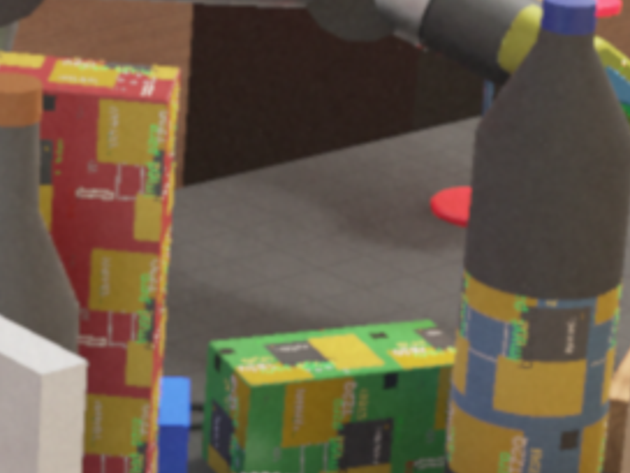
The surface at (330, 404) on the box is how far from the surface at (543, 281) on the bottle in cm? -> Looks like 17 cm.
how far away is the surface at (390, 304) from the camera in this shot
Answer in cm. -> Somewhere near 212 cm.
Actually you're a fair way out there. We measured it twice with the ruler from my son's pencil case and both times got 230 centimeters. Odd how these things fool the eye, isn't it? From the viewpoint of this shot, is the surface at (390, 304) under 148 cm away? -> No.
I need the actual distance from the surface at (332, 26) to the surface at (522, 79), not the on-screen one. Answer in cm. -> Straight line: 38 cm.
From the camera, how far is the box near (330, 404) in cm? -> 198 cm.
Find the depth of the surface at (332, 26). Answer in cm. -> Depth: 221 cm.
